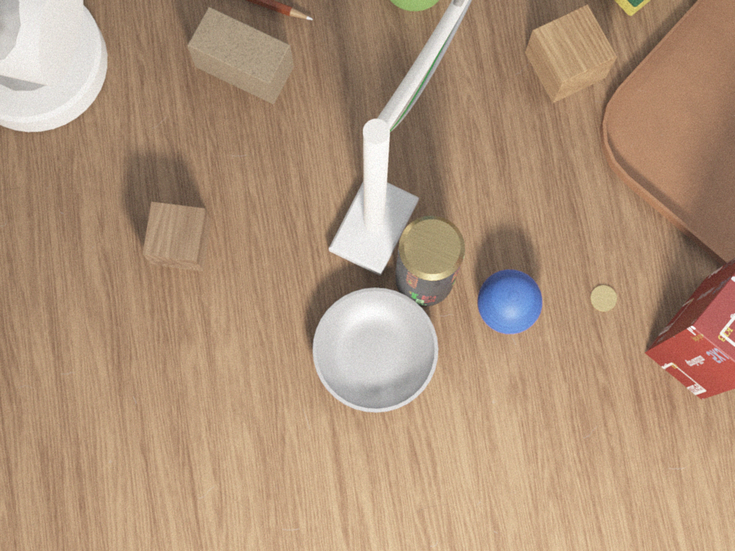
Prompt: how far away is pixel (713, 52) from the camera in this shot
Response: Around 1126 mm

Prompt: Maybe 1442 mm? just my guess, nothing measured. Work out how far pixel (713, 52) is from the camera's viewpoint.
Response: Around 1126 mm

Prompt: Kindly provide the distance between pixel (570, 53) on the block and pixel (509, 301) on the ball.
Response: Around 232 mm

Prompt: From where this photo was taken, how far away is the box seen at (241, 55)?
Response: Around 1069 mm

